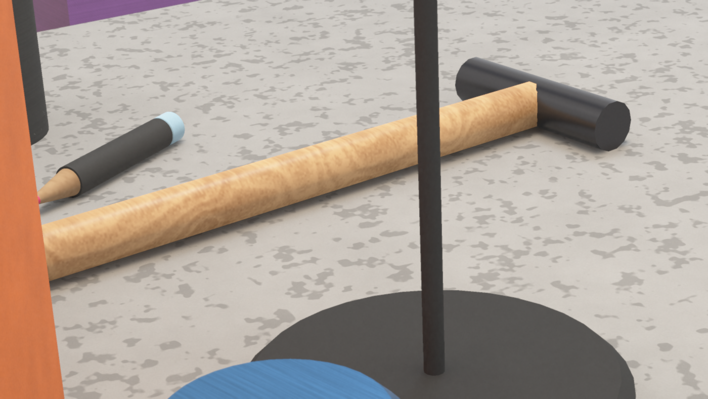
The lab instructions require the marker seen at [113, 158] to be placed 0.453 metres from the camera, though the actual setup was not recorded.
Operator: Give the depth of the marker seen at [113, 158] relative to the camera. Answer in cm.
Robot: 76.1
